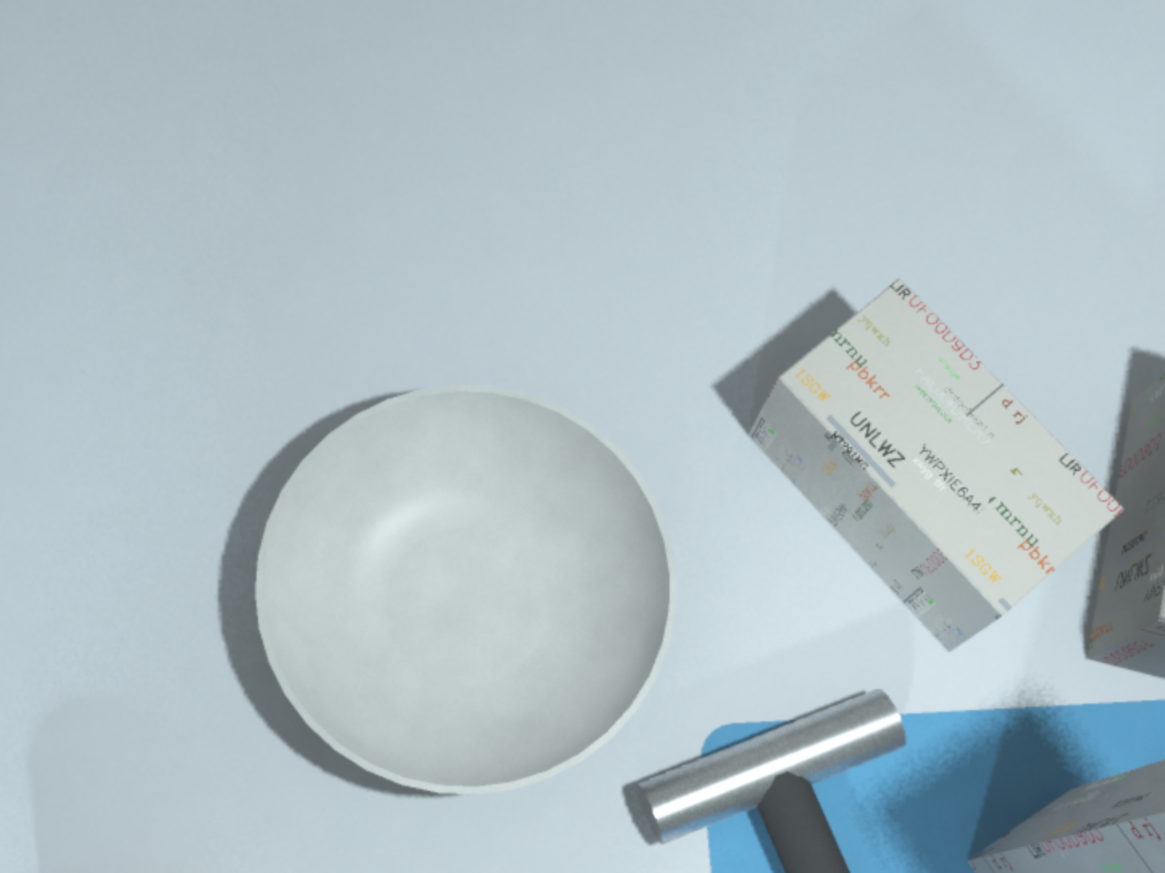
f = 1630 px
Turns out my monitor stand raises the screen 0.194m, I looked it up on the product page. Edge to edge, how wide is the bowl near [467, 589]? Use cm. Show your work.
Distance from the camera ≈ 67.1 cm
Endpoints: (279, 683), (652, 496)
Size in pixels = √((652 − 279)² + (683 − 496)²) = 417 px
Real size = distance from the camera × size in pixels ÷ focal length = 67.1 × 417 ÷ 1630 = 17.2 cm
